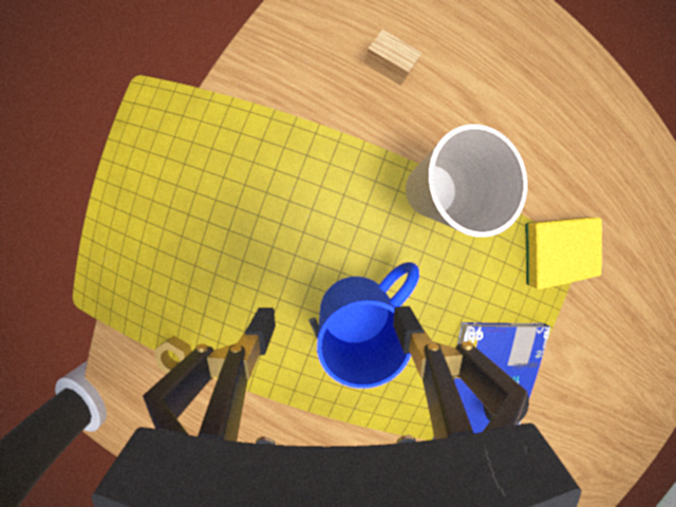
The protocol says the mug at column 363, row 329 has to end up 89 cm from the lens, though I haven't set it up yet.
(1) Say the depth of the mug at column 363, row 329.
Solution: 32.2 cm
